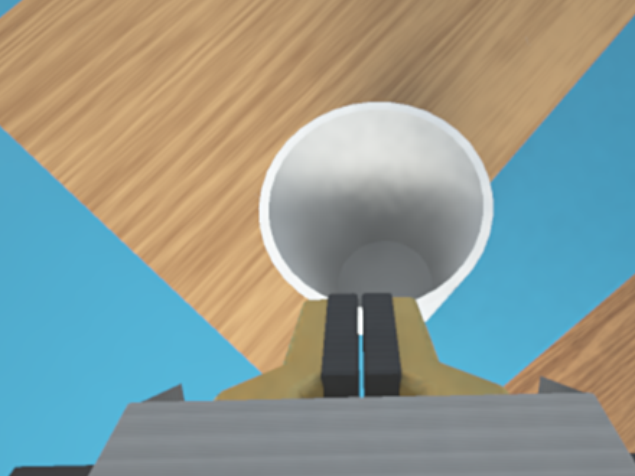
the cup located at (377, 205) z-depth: 26.2 cm
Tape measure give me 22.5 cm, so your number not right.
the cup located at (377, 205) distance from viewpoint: 22.5 cm
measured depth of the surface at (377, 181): 20.9 cm
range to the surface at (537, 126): 26.6 cm
